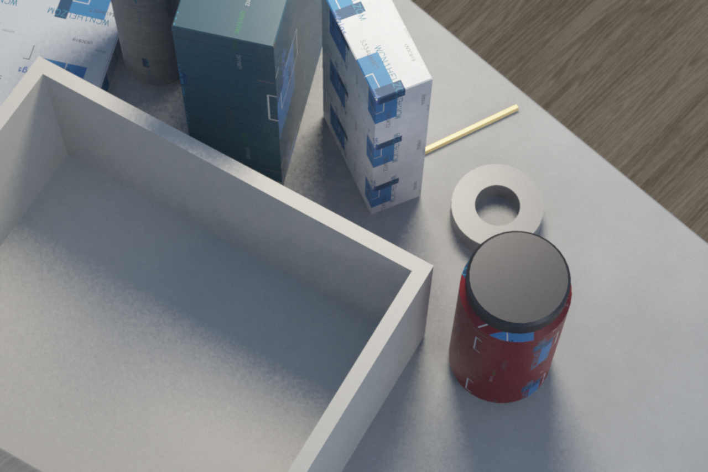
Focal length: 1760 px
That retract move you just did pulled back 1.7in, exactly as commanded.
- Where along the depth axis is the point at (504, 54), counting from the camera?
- The camera is 93.5in from the point at (504, 54).
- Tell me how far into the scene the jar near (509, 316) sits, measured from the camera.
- Its depth is about 42.1in.
